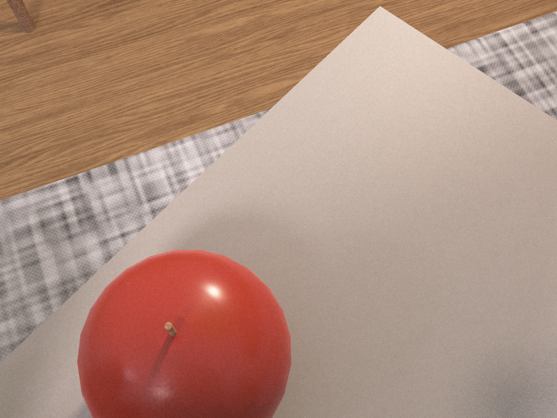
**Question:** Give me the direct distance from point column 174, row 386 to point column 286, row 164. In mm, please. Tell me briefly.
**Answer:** ~152 mm

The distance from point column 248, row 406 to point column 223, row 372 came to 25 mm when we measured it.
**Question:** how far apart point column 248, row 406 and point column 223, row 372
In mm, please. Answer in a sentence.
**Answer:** I get 25 mm.

